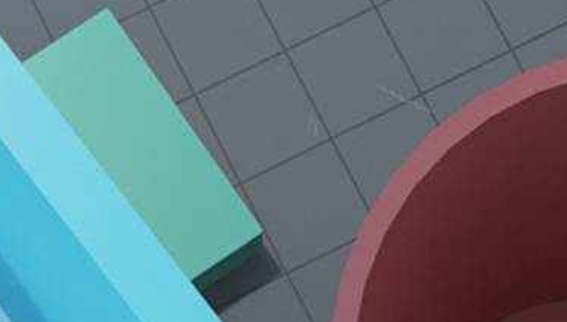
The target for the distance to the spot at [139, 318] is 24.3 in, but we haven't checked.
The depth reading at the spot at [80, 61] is 20.1 in.
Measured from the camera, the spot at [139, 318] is 13.5 in away.
